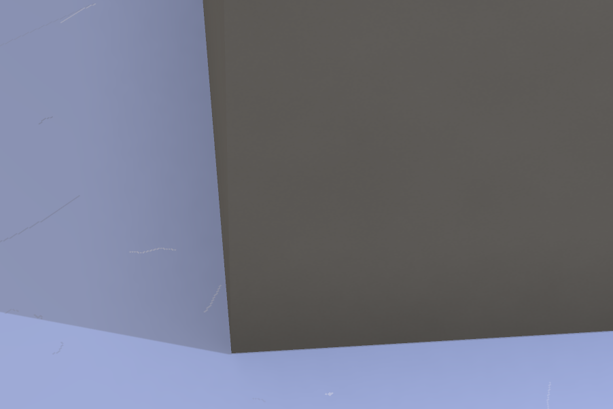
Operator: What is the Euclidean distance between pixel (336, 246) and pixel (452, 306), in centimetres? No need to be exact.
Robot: approx 4 cm
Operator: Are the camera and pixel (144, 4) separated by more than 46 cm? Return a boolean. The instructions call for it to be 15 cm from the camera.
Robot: True
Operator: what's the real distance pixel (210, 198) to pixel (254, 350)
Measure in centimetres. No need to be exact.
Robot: I'd say 6 cm.
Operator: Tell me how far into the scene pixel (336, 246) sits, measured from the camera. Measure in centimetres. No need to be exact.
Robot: 52 cm.
